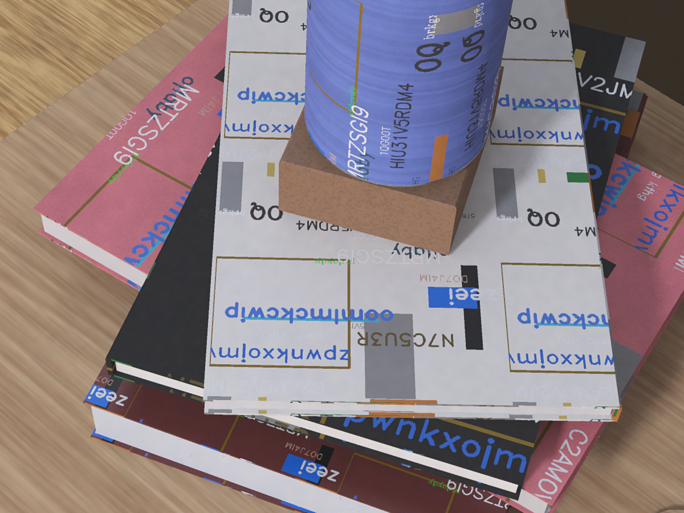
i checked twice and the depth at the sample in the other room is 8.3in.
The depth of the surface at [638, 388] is 21.6in.
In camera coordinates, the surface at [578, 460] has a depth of 19in.
